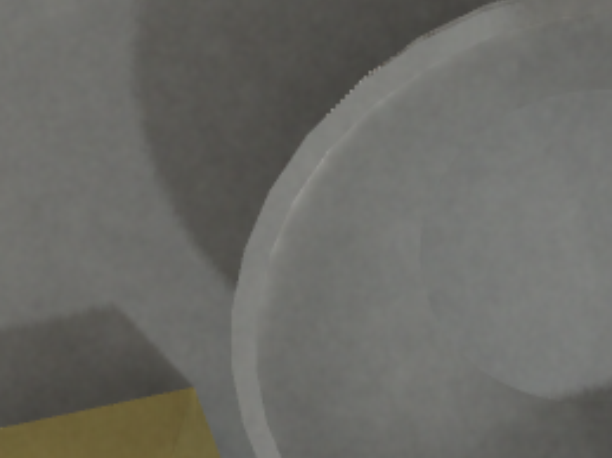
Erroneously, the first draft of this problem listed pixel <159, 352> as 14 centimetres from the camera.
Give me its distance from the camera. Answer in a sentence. The camera is 21 centimetres from pixel <159, 352>.
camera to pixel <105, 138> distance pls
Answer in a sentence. The camera is 19.6 centimetres from pixel <105, 138>.
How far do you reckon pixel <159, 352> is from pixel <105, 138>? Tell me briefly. About 3.6 centimetres.
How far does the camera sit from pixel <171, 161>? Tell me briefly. Maybe 19.6 centimetres.
